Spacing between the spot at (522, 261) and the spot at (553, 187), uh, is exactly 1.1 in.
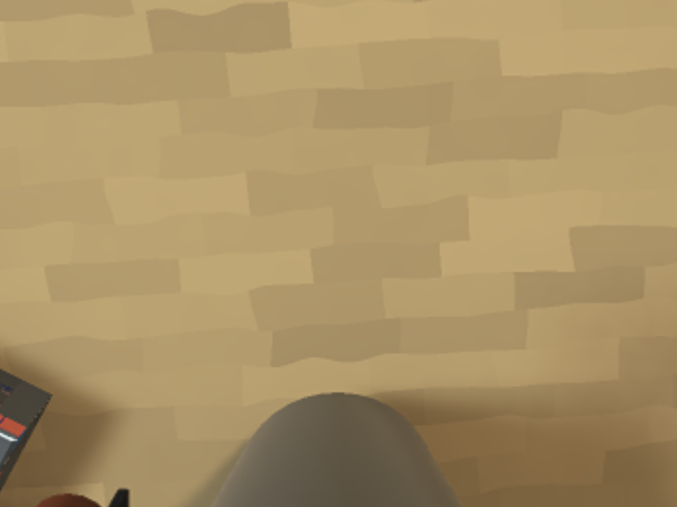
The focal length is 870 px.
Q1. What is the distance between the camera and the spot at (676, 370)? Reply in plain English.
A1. 12.3 in.

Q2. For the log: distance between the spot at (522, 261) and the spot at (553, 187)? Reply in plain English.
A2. It comes to 1.1 in.

